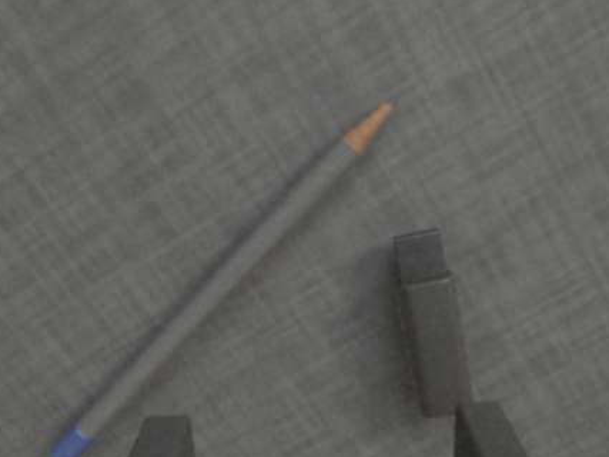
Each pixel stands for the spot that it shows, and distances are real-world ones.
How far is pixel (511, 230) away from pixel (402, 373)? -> 0.05 m
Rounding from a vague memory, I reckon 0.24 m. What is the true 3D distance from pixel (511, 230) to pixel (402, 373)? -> 0.05 m
